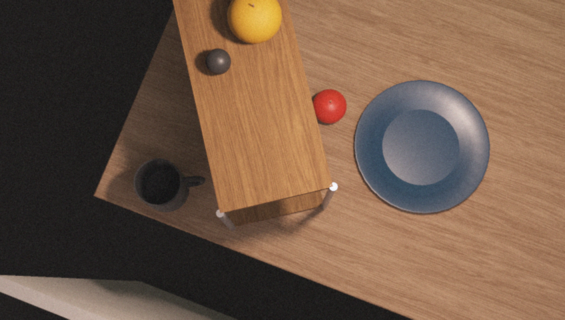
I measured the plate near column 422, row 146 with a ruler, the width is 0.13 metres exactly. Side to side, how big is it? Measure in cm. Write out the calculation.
Actual span = 13.0 cm (from the question)
So the width is 13.0 cm.
